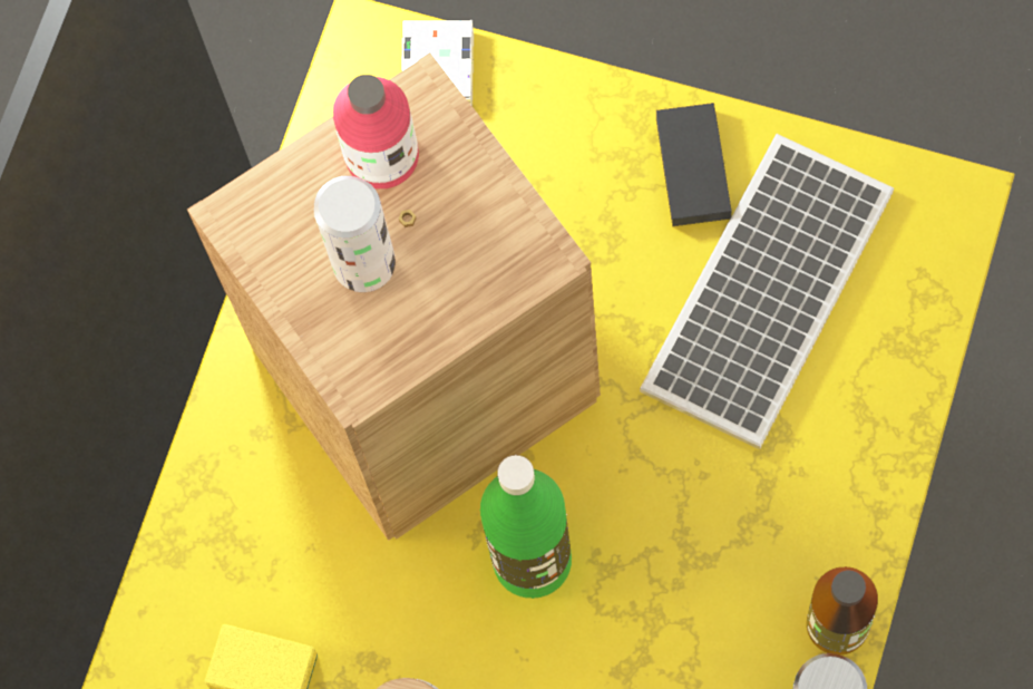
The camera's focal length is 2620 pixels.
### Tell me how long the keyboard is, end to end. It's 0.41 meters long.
0.41 meters.

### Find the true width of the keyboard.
0.18 meters.

